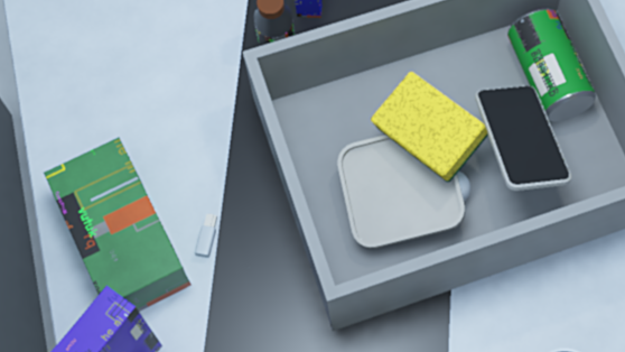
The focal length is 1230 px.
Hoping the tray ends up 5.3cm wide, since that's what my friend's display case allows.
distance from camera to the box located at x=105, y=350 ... 120cm
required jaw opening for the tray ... 10.9cm
